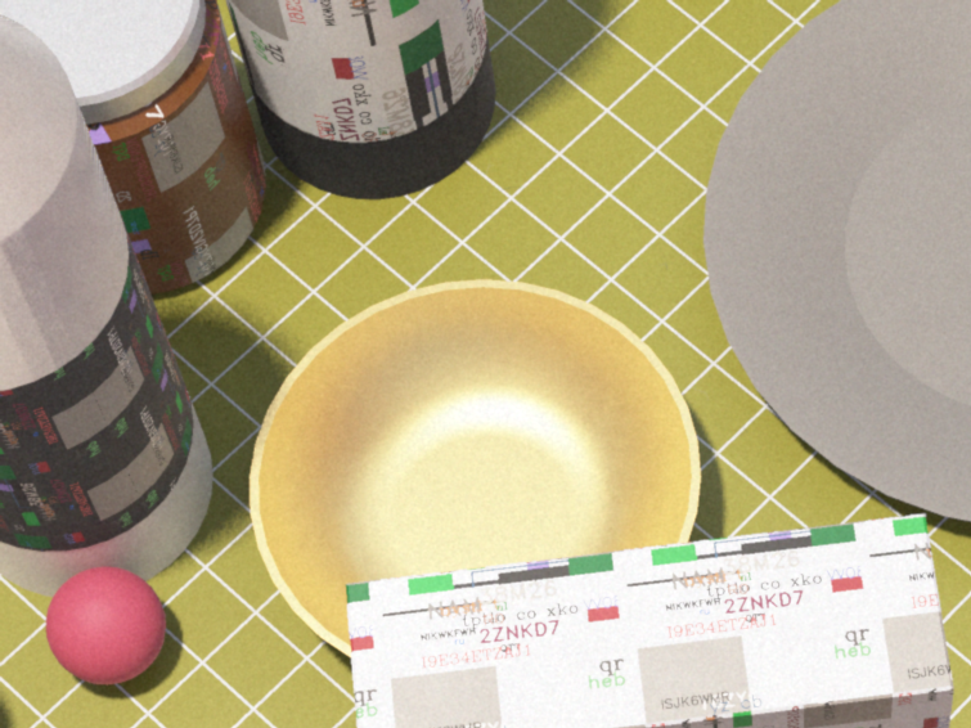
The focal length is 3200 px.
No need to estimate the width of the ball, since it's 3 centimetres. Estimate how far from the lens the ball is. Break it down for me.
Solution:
Physical size = 3.0 cm (as stated)
Opposite edges: (63, 667), (147, 583)
Size in pixels = sqrt((147 - 63)^2 + (667 - 583)^2) = 119 px
Depth = focal length * physical size / size in pixels = 3200 * 3.0 / 119 = 80.7 cm
